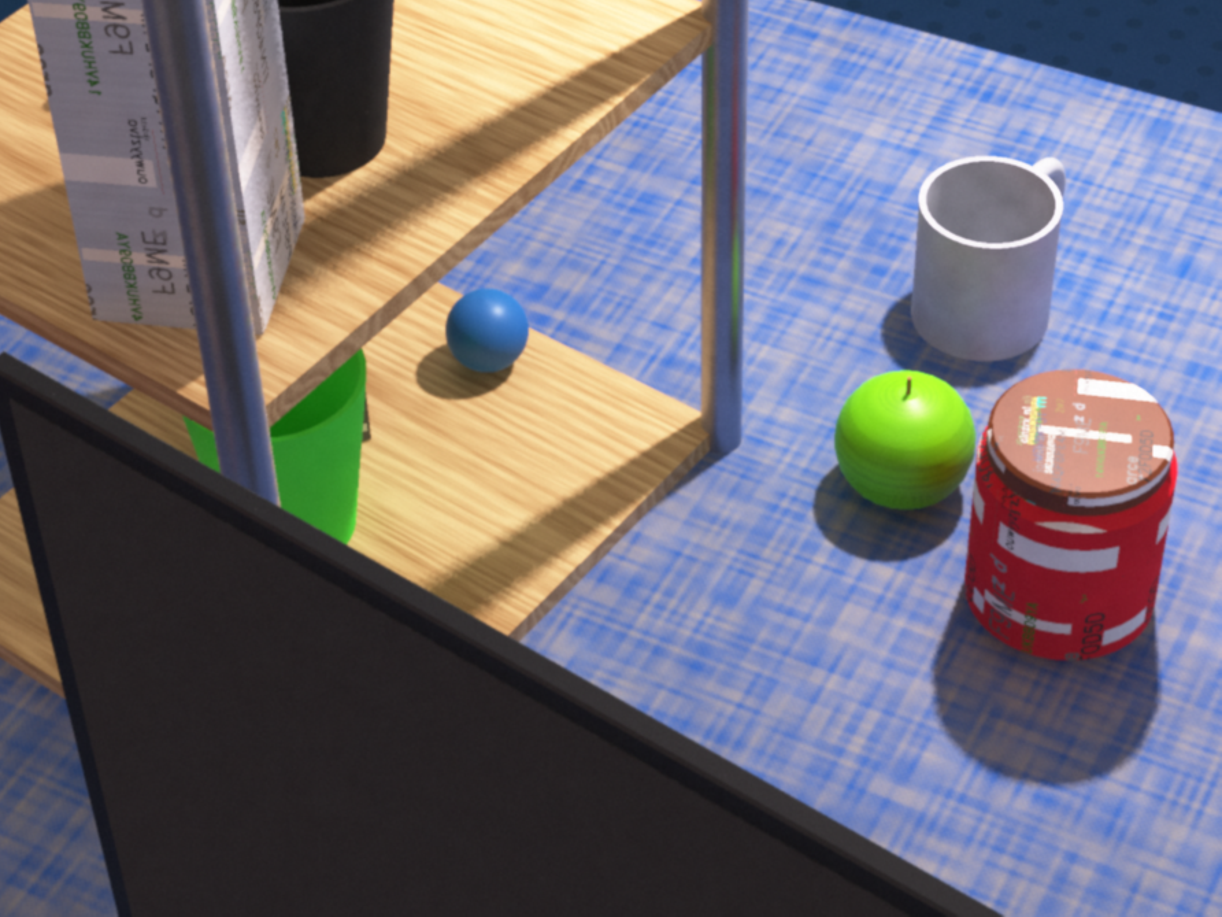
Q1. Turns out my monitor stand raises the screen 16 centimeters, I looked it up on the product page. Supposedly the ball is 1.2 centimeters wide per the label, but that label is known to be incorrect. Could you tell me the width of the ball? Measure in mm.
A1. 42 mm wide.

